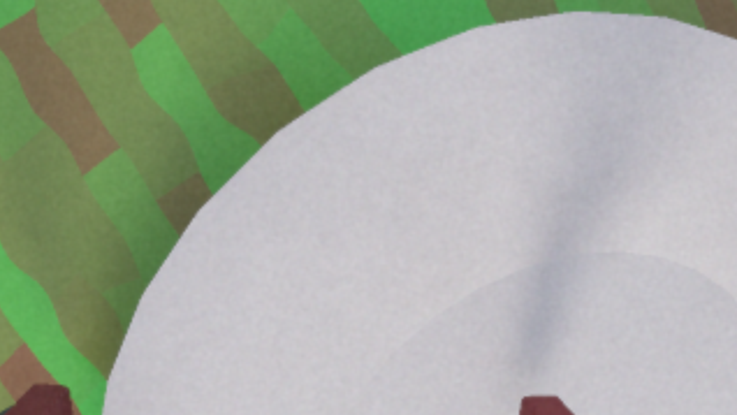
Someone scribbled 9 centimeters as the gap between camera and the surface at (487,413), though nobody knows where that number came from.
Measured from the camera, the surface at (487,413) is 11 centimeters away.
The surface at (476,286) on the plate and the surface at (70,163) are 7 centimeters apart.
